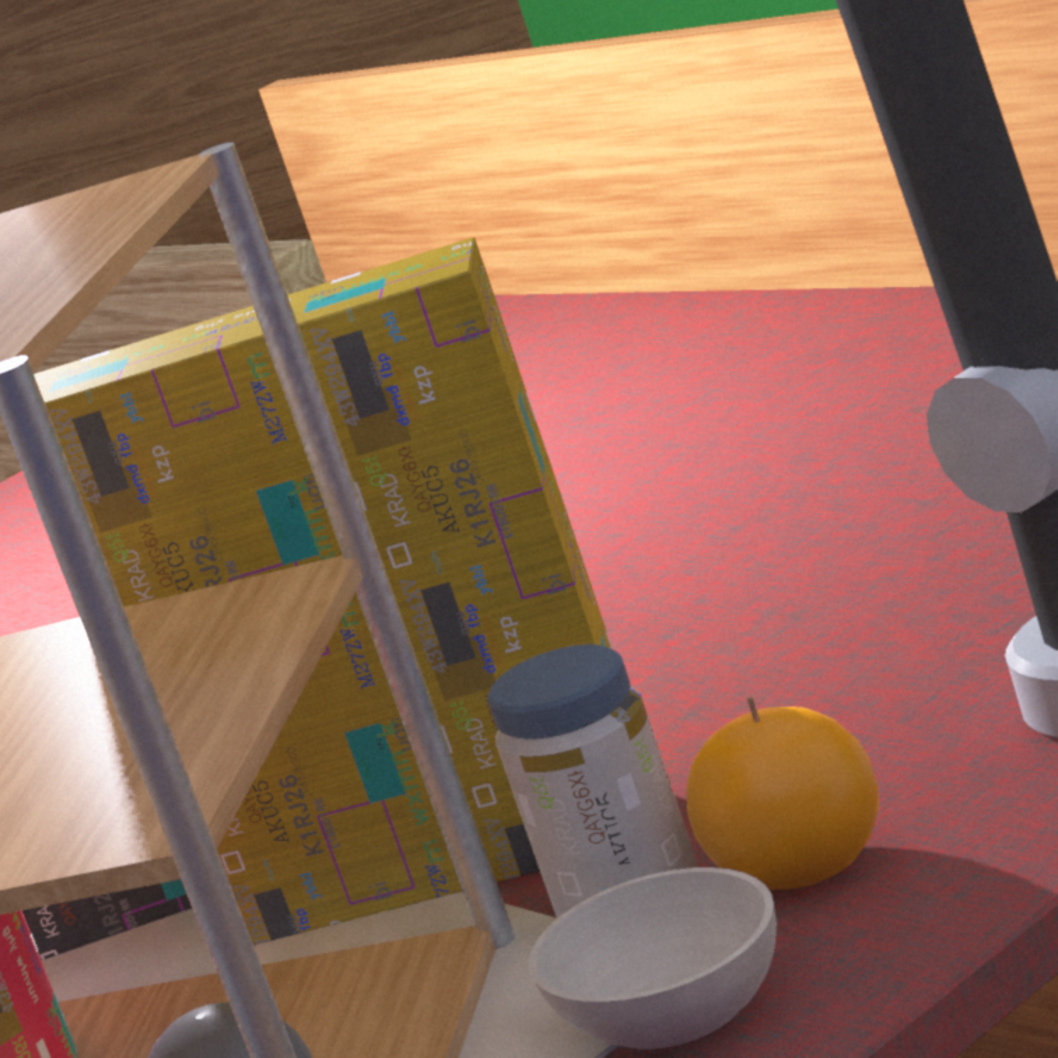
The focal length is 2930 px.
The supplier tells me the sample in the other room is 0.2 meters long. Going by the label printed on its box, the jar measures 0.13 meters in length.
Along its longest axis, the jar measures 0.13 meters.
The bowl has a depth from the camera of 1.52 meters.
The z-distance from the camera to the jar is 1.54 meters.
